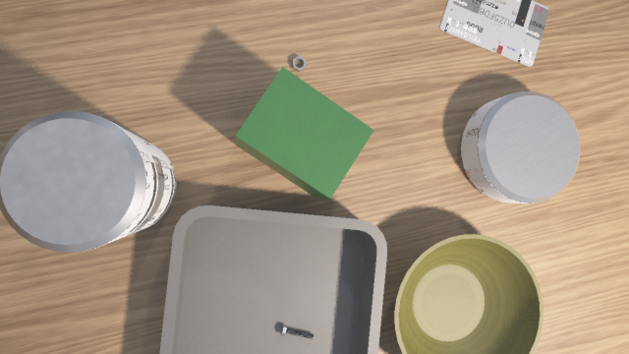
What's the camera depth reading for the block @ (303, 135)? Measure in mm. 295 mm
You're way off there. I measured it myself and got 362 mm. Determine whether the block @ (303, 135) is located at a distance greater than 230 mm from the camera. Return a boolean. true
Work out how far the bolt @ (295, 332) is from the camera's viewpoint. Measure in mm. 419 mm
